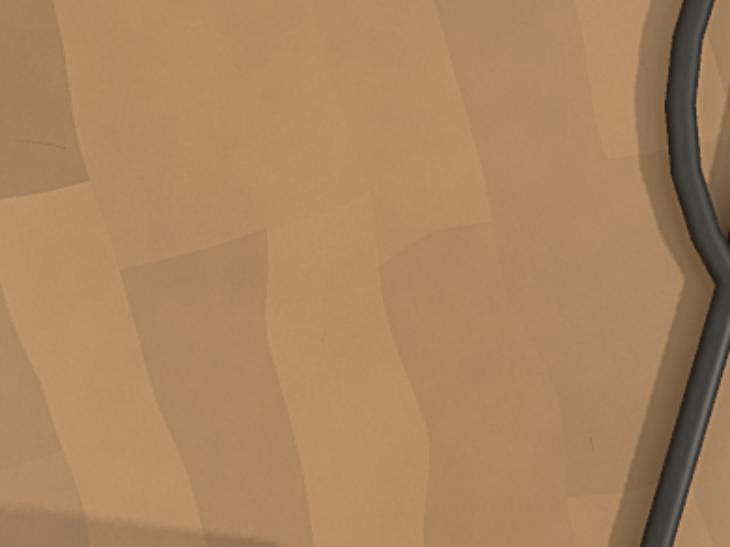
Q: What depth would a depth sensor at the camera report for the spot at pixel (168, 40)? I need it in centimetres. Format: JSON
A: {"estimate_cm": 20.2}
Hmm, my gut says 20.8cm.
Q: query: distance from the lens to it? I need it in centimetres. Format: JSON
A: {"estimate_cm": 20.2}
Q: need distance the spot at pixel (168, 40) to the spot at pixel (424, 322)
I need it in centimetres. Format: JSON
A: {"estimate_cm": 8.5}
